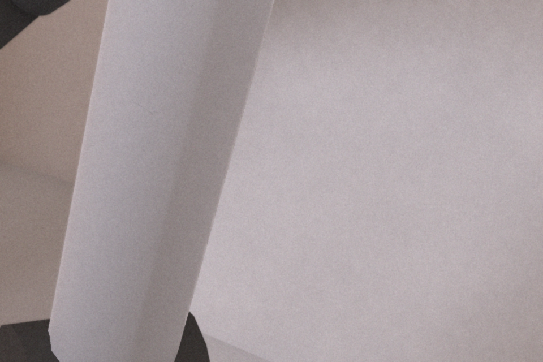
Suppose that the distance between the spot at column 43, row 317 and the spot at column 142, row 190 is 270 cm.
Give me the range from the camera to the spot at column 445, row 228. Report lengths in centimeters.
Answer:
approx. 77 cm
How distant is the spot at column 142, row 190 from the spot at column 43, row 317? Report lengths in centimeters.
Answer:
270 cm
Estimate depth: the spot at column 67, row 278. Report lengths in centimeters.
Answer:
approx. 53 cm
